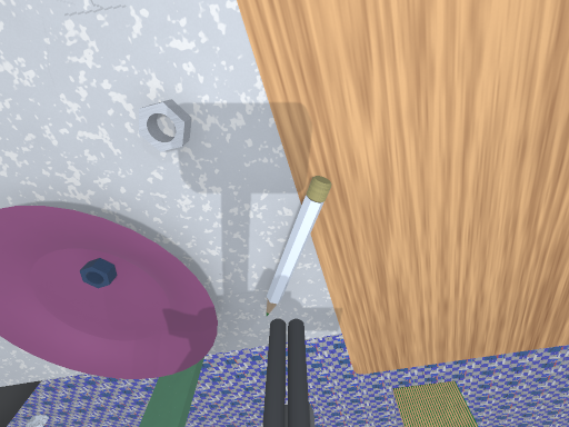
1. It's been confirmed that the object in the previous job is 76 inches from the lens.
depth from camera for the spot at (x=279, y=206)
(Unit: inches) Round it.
6 inches
